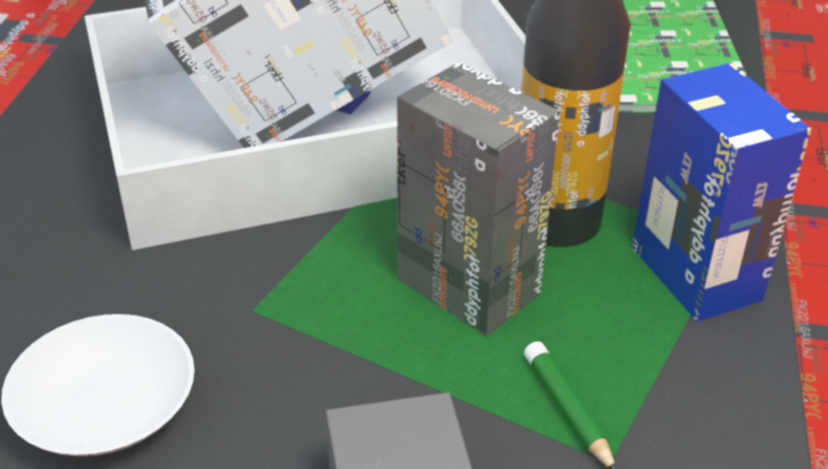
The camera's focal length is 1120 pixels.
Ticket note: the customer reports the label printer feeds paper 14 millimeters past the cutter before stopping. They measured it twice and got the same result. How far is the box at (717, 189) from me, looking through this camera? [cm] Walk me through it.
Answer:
Actual span ≈ 18.7 cm
Opposite edges: (698, 321), (741, 71)
Span in the image = √((741 − 698)² + (321 − 71)²) = 254 px
Distance from the camera = focal length × actual span ÷ span in the image = 1120 × 18.7 ÷ 254 = 82.5 cm
